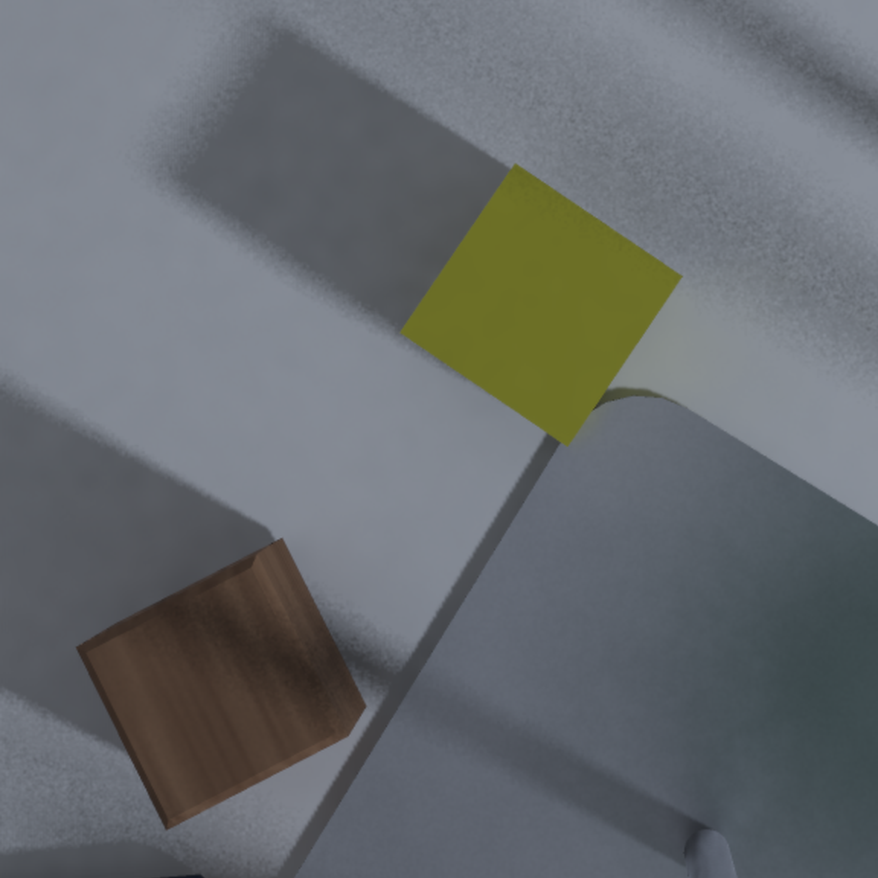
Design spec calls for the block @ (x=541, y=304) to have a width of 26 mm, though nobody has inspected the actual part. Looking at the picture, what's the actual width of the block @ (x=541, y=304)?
33 mm
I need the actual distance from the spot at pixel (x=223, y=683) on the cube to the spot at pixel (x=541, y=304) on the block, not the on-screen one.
78 mm
